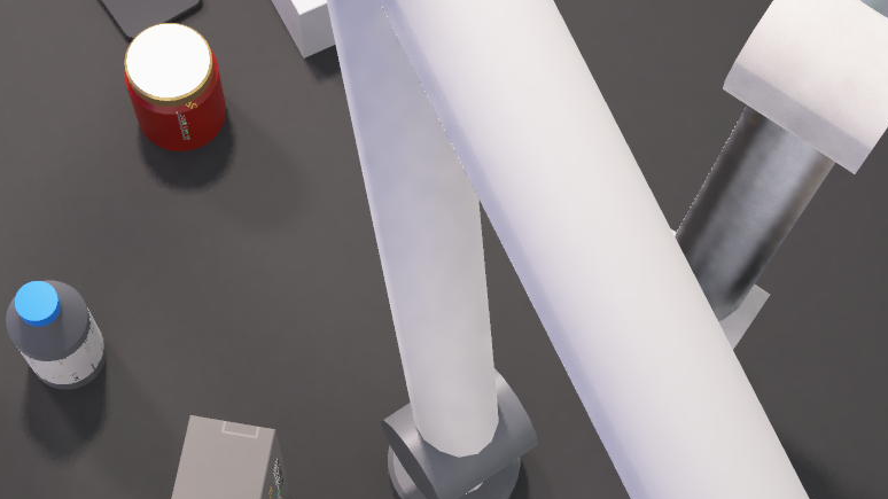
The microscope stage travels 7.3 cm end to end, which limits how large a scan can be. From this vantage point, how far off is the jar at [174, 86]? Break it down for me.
True size: about 7.0 cm
Opposite edges: (132, 100), (218, 73)
Apparent size = sqrt((218 - 132)^2 + (100 - 73)^2) = 90 px
Focal length: about 1650 px
Depth = focal length * true size / apparent size = 1650 * 7.0 / 90 = 128.3 cm
